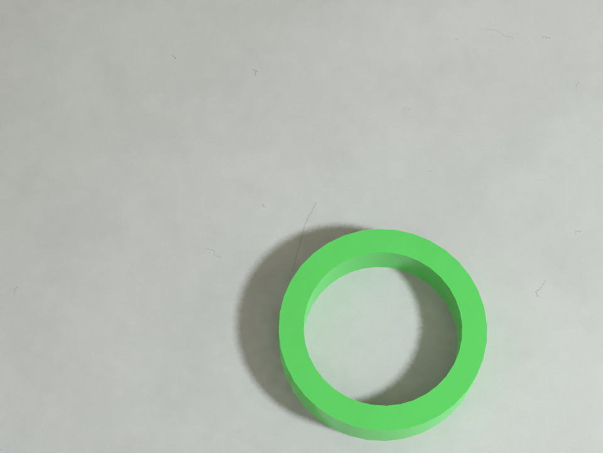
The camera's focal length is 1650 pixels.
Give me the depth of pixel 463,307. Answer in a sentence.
It's roughly 79.2 cm from the lens.

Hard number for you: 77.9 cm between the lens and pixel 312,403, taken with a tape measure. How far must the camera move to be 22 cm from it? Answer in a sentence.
It works out to 55.9 cm.

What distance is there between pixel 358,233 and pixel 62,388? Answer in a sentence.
It comes to 16.3 cm.

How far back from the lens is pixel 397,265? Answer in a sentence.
The camera is 81.8 cm from pixel 397,265.

